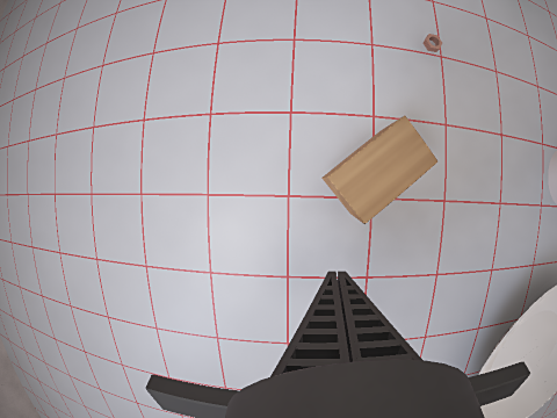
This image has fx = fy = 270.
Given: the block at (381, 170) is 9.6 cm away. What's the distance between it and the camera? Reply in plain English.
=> 9.6 cm.
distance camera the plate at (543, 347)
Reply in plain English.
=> The depth is 12.5 cm.
